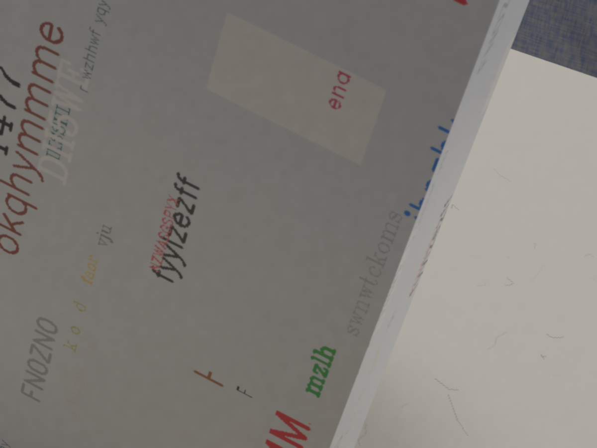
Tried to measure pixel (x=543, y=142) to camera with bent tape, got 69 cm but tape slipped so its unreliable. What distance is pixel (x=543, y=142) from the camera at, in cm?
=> 95.8
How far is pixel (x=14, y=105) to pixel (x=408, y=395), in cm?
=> 23.6
